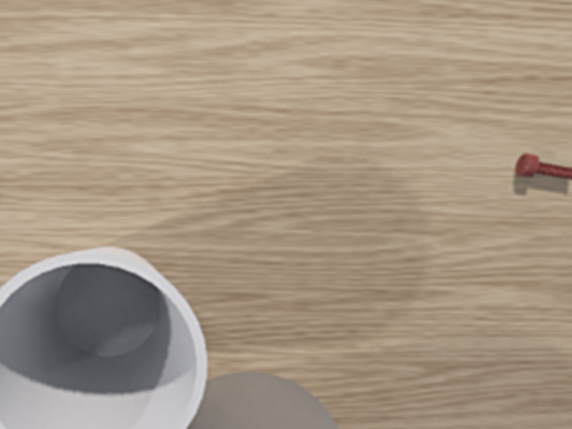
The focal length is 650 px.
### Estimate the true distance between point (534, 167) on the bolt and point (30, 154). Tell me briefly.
~20cm

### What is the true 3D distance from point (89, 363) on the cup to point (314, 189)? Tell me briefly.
Approximately 11.5cm.

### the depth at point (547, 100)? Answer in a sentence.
I'd estimate 28.7cm.

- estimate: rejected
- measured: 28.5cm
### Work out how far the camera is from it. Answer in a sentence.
The camera is 28.5cm from point (547, 100).

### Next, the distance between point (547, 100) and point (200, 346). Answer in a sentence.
It comes to 18.3cm.

